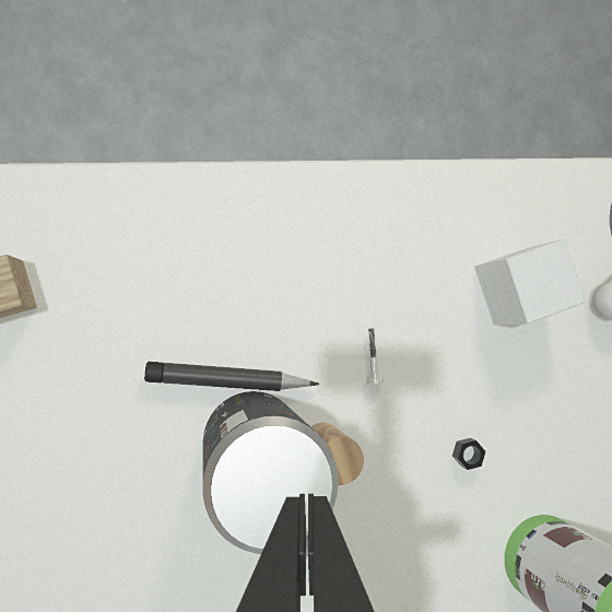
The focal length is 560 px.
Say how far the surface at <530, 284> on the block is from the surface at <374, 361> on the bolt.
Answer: 118 millimetres
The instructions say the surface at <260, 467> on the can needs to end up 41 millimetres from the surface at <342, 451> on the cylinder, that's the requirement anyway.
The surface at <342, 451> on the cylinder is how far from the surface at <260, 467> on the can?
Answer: 88 millimetres
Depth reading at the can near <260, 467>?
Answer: 268 millimetres
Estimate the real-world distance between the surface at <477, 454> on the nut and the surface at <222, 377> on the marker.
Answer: 195 millimetres
